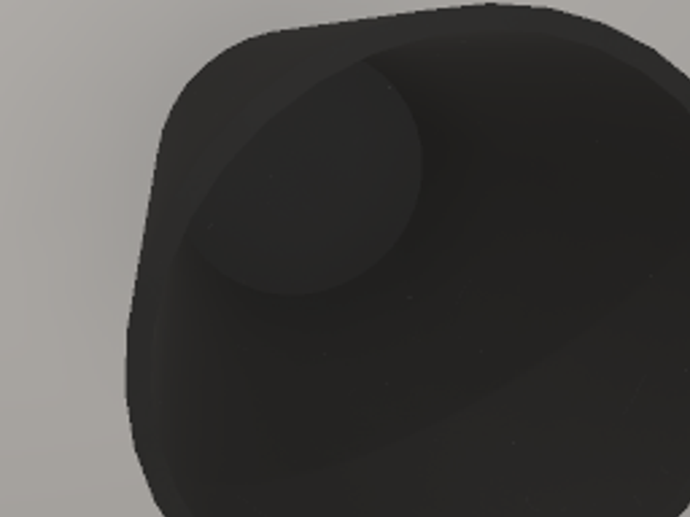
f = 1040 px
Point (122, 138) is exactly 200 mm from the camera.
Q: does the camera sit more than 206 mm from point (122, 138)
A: No.
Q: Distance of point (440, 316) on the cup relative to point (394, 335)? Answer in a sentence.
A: The direct distance between point (440, 316) on the cup and point (394, 335) works out to 10 mm.
